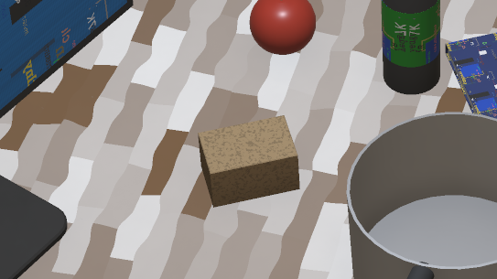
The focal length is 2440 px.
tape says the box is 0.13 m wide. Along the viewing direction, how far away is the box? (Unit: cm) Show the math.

True span = 13.0 cm (as stated)
Endpoints: (202, 170), (296, 150)
Span in pixels = √((296 - 202)² + (170 - 150)²) = 96 px
Distance = focal length × true span / span in pixels = 2440 × 13.0 / 96 = 330.4 cm
